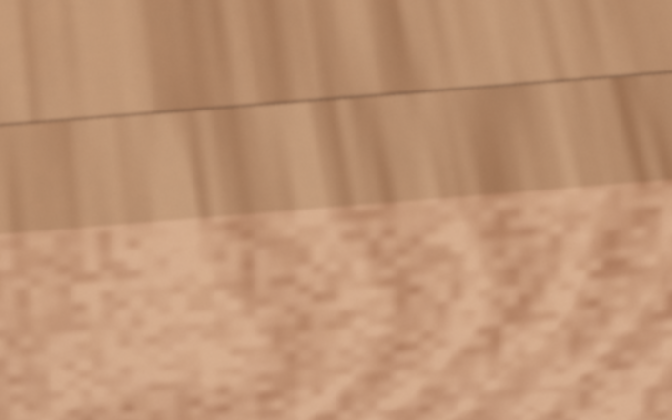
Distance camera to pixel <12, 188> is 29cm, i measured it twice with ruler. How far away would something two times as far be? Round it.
That comes to 58cm.
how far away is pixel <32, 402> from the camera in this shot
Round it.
30cm from the camera.
